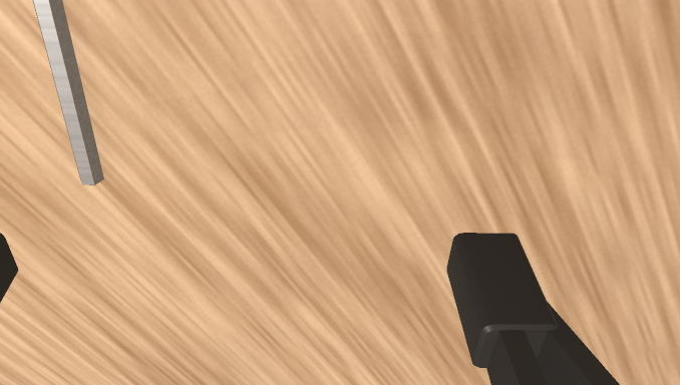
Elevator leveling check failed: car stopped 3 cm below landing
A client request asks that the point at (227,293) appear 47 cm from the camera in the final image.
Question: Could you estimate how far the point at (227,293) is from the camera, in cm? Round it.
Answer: 13

